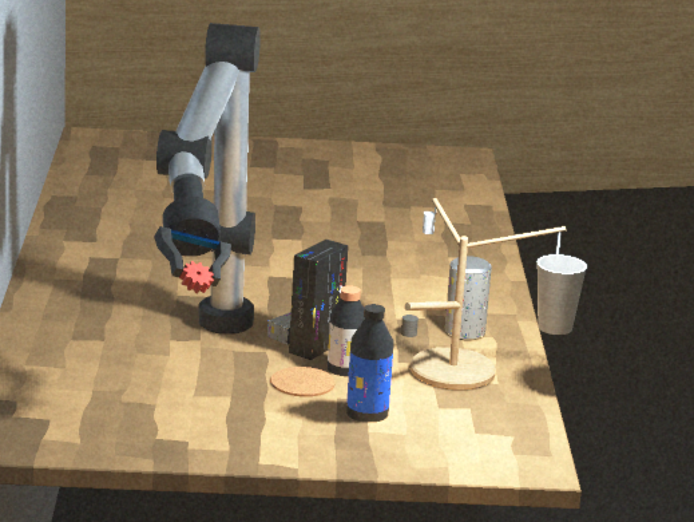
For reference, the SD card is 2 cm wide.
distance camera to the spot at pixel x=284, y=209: 377 cm.
